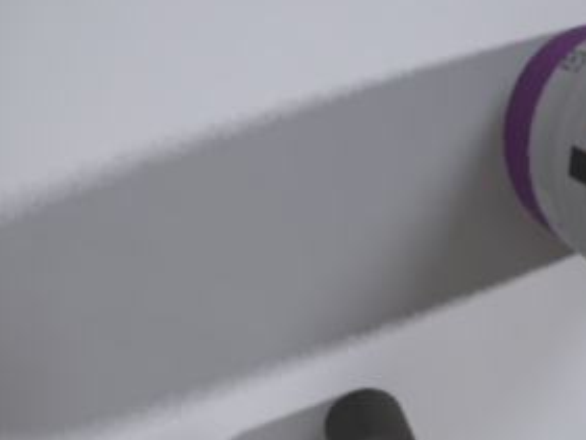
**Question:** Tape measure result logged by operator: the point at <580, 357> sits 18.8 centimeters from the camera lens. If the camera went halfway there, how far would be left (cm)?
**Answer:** 9.4 centimeters.

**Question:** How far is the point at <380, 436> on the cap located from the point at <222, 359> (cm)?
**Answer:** 4.3 centimeters.

